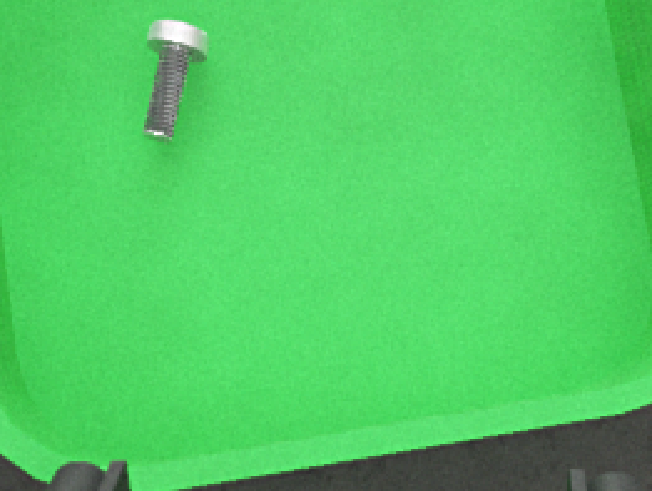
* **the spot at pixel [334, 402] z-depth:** 0.207 m
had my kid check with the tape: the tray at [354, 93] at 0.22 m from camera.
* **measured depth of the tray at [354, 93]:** 0.22 m
